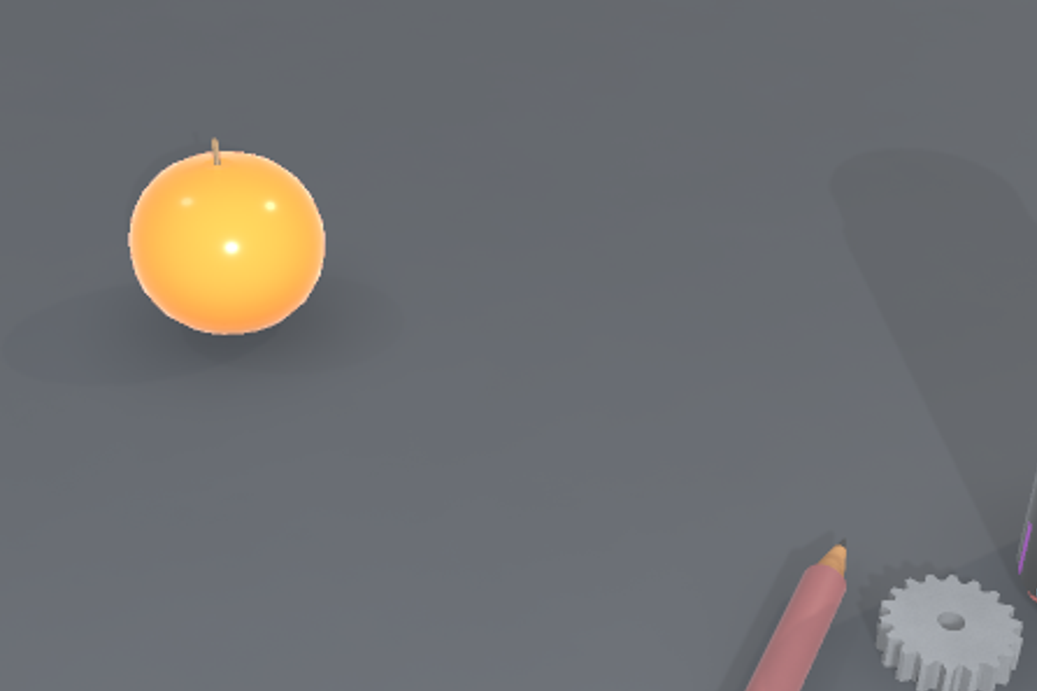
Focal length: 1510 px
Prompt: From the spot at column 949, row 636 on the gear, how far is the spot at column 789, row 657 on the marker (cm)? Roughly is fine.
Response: 5

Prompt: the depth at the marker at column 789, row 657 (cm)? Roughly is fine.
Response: 46

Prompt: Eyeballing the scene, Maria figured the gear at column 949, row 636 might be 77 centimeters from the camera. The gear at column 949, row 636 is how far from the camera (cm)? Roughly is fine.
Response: 47

